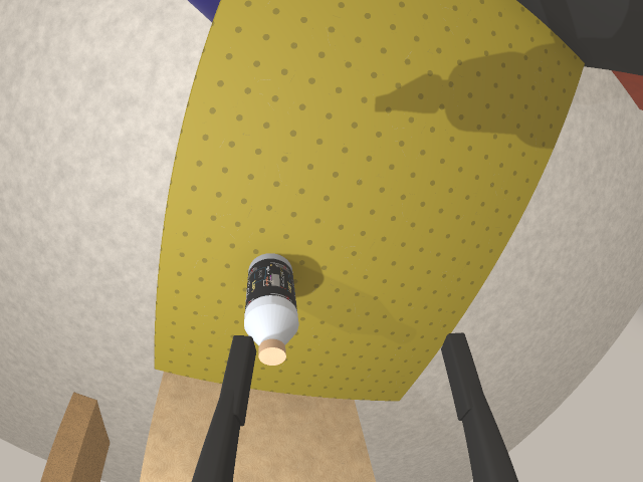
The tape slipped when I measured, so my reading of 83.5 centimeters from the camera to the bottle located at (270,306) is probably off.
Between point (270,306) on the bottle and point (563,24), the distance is 58 centimeters.
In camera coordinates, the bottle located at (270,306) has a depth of 36.4 centimeters.
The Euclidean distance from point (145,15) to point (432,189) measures 129 centimeters.
